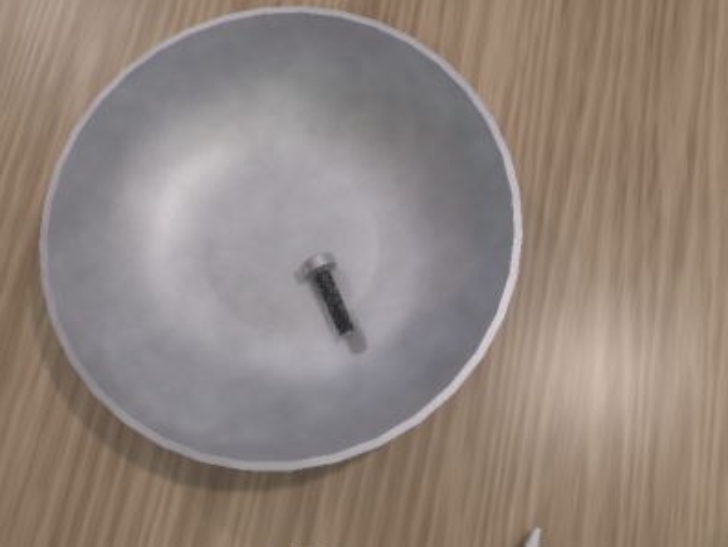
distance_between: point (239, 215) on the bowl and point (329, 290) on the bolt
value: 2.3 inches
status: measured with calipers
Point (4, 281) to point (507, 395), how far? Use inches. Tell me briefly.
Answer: 9.1 inches
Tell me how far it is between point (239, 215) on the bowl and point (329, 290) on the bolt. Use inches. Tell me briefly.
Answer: 2.3 inches
